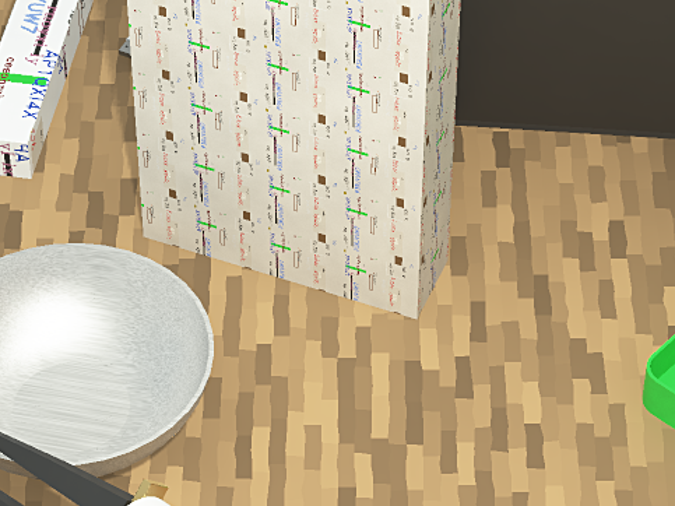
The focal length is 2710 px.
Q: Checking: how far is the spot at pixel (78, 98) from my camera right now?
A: In camera coordinates, the spot at pixel (78, 98) has a depth of 1.91m.
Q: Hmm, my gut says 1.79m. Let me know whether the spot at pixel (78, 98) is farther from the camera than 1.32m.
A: yes
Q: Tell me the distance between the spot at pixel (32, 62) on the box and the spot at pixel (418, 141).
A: The distance from the spot at pixel (32, 62) on the box to the spot at pixel (418, 141) is 0.36m.
